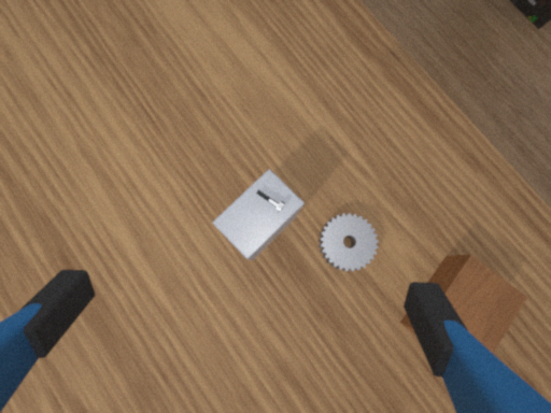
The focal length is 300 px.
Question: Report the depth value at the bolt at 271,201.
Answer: Somewhere near 9 inches.

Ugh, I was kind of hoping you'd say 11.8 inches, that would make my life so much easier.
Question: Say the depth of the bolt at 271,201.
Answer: I'd say 9 inches.

